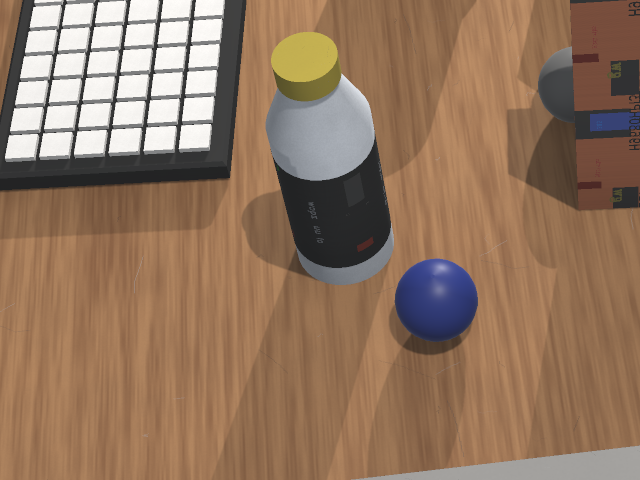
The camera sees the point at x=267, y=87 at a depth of 976 millimeters.
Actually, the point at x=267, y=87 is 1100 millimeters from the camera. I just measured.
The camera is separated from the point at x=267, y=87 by 1100 millimeters.
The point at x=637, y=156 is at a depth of 969 millimeters.
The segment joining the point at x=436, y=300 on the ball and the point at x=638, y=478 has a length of 460 millimeters.
